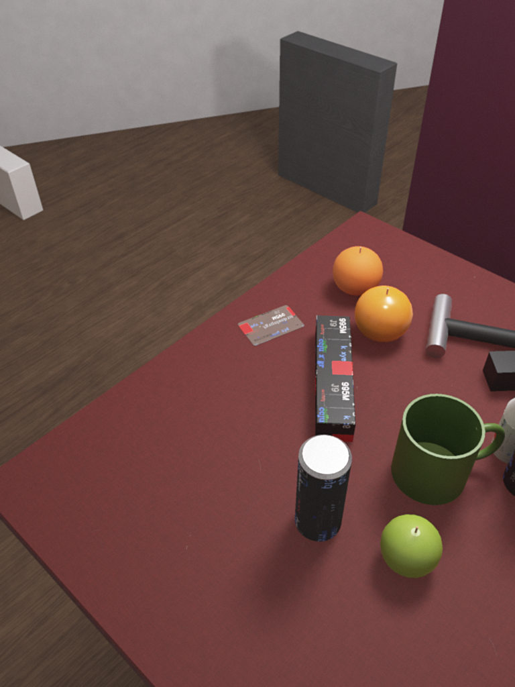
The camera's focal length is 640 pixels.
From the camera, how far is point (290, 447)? 80.2 centimetres.
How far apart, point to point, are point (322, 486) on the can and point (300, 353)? 31.4 centimetres.
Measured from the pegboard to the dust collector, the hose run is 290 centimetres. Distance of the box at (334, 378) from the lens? 83.2 centimetres.
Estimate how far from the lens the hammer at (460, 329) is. 91.6 centimetres.
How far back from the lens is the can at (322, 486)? 62.9 centimetres.
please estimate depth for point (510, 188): 114.7 centimetres.
